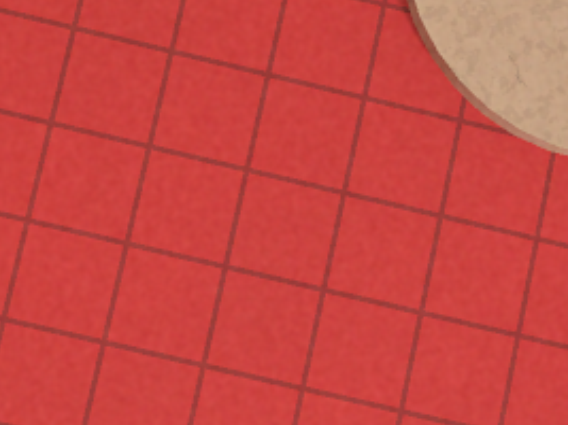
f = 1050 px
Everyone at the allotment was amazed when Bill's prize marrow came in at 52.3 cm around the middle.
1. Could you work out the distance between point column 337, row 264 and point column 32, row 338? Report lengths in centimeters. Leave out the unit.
6.8
